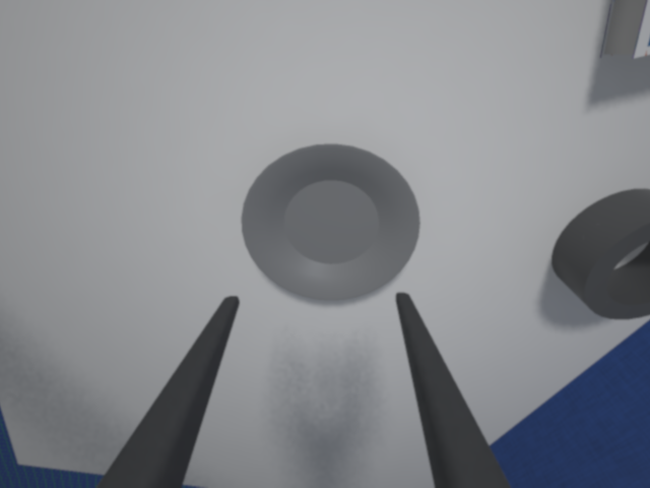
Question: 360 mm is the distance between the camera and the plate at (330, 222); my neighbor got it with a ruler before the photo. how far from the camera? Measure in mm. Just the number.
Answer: 360

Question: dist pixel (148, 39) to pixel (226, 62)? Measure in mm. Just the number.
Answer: 66

